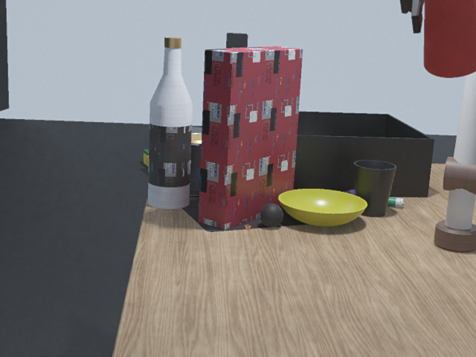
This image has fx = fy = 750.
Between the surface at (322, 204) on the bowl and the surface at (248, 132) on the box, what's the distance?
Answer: 0.7 feet
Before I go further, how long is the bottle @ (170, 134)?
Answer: 1 foot
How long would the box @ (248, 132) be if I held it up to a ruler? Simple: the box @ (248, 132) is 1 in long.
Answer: About 1 foot, going by the photo. Is 1 in a typo?
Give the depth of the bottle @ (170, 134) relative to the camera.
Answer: 4.3 feet
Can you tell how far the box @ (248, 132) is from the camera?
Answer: 4.1 feet
